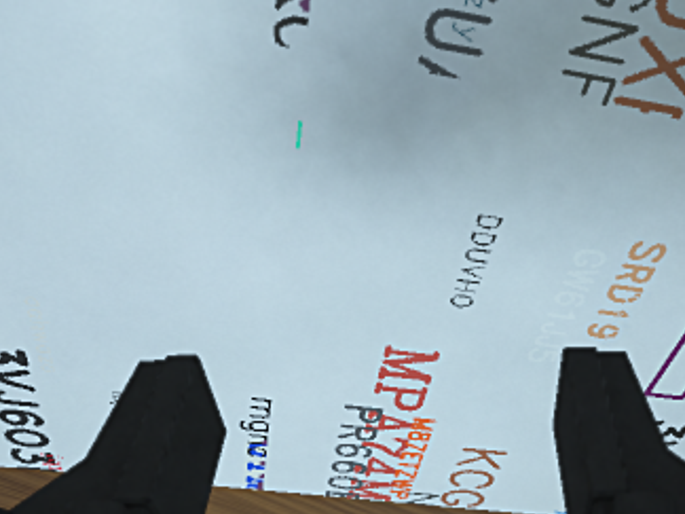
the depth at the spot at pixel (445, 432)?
Relative to the camera, the spot at pixel (445, 432) sits at a depth of 8.1 in.

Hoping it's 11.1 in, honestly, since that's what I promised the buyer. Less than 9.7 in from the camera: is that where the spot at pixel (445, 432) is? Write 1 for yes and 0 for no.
1

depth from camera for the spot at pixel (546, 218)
Relative to the camera, the spot at pixel (546, 218) sits at a depth of 5.8 in.

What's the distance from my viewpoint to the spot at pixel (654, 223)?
The distance between the lens and the spot at pixel (654, 223) is 5.8 in.

